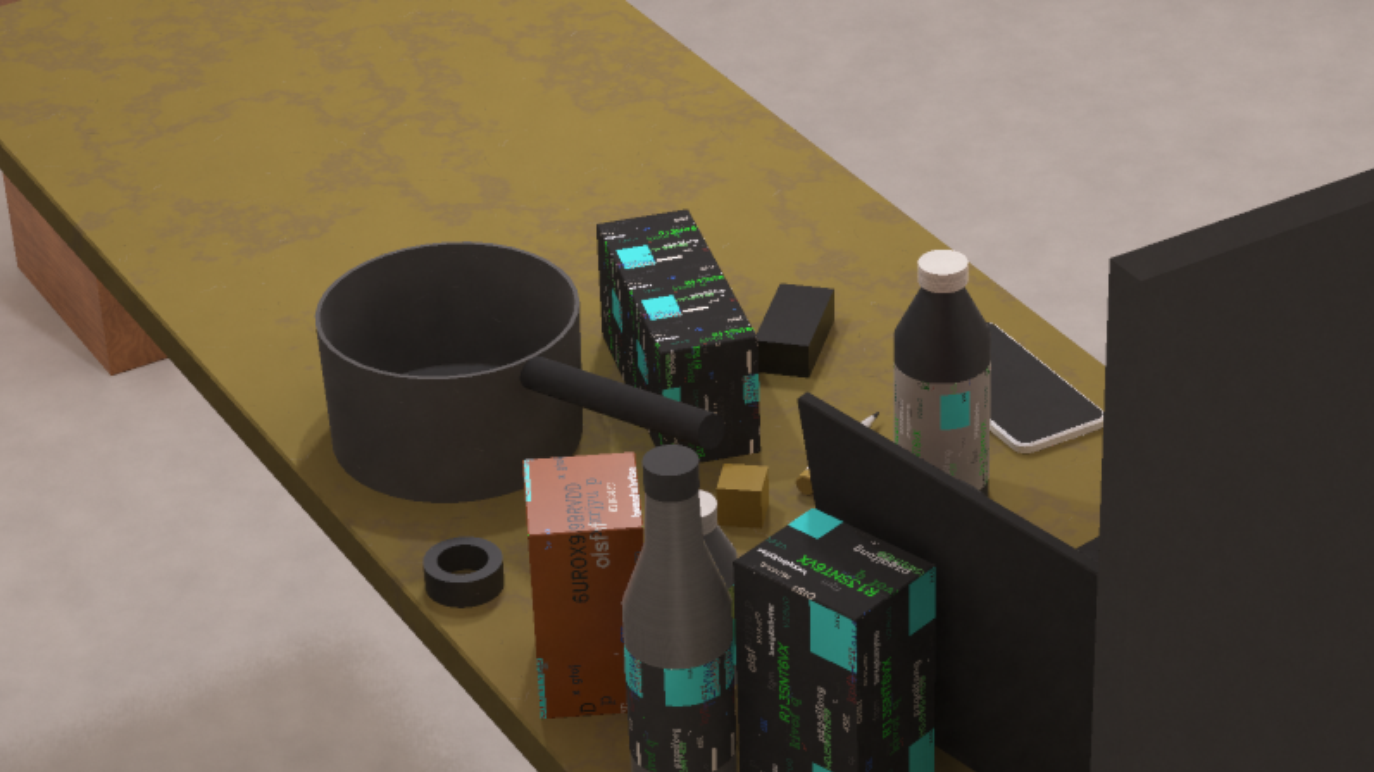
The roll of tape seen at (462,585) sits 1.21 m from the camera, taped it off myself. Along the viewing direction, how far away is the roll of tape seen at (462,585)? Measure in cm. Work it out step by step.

Distance = 121.0 cm, as given
So the depth is 121.0 cm.
